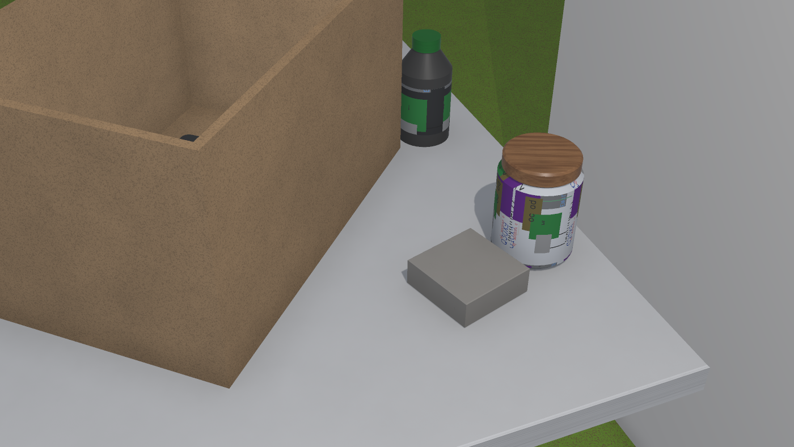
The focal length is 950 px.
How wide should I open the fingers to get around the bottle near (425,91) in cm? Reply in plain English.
In reality, the bottle near (425,91) is 5.2 cm wide.

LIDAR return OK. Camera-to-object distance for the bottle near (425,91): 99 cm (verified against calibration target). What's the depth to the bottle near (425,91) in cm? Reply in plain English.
The depth of the bottle near (425,91) is 99 cm.

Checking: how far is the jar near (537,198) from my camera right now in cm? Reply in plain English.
Measured from the camera, the jar near (537,198) is 81.3 cm away.

